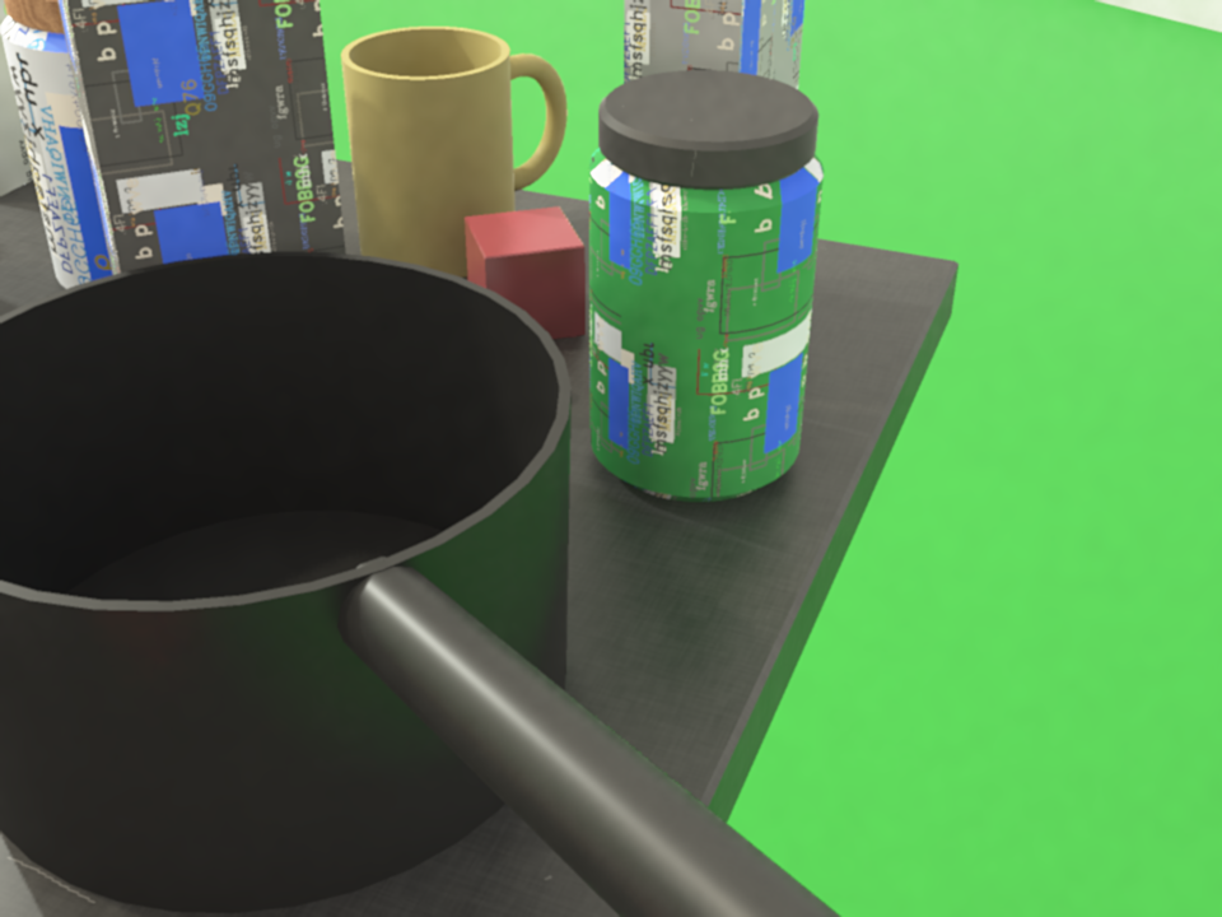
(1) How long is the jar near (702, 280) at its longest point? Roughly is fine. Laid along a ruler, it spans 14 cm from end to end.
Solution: 14 cm
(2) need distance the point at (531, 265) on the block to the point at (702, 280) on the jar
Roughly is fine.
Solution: approximately 14 cm
